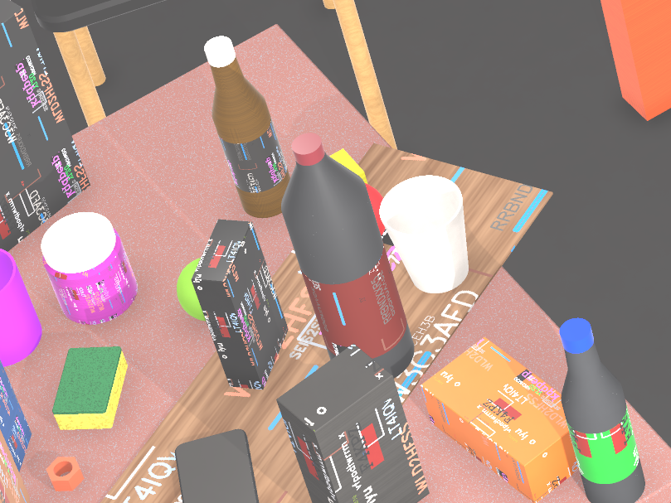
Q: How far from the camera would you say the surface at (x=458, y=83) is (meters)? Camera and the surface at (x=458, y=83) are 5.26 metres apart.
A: 5.26 metres
